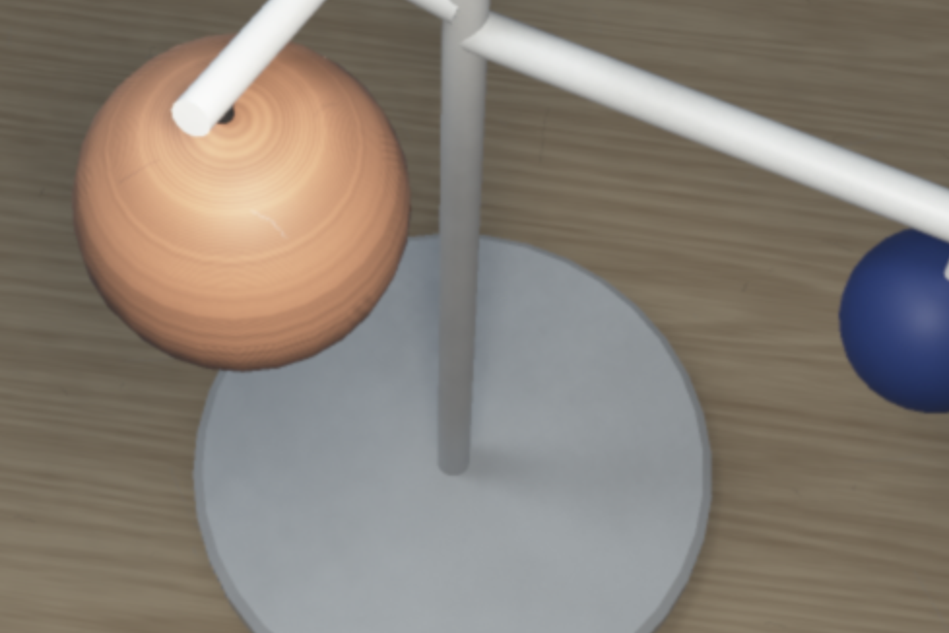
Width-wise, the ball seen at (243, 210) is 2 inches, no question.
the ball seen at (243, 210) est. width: 2 inches
